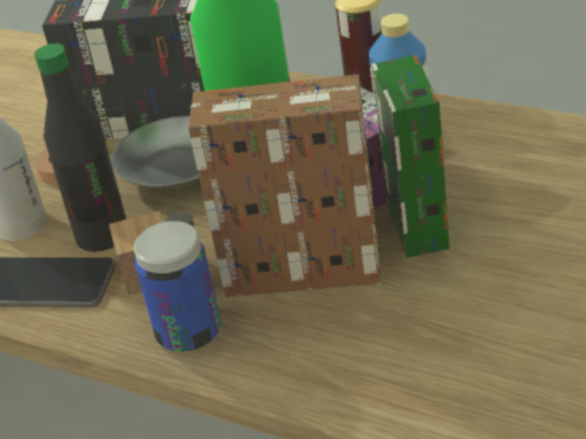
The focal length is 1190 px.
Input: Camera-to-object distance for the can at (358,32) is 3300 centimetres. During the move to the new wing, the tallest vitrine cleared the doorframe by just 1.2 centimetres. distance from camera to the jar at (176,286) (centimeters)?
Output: Estimated at 107.5 centimetres.
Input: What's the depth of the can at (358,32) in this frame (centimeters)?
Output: I think there's been a mix-up: it looks like 136.1 centimetres, not 3300 centimetres.
